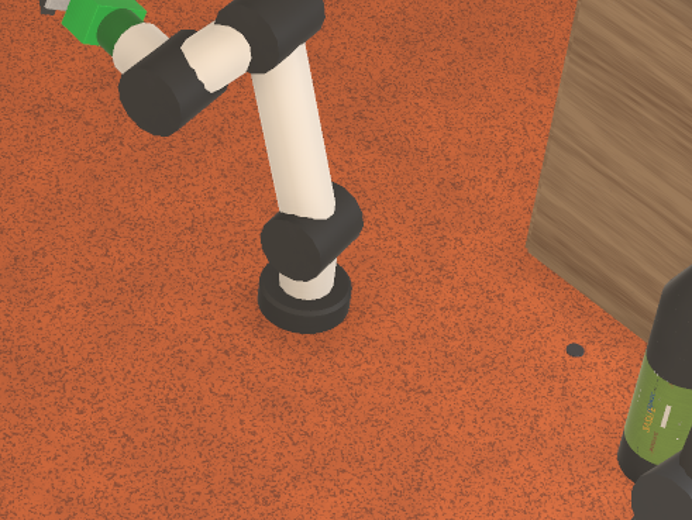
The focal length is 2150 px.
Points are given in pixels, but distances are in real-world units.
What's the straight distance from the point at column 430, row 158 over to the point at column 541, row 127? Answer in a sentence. Taking depth into account, the point at column 430, row 158 and the point at column 541, row 127 are 0.16 m apart.
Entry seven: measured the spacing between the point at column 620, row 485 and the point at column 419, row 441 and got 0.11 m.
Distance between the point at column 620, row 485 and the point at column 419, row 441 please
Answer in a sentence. The Euclidean distance from the point at column 620, row 485 to the point at column 419, row 441 measures 0.11 m.
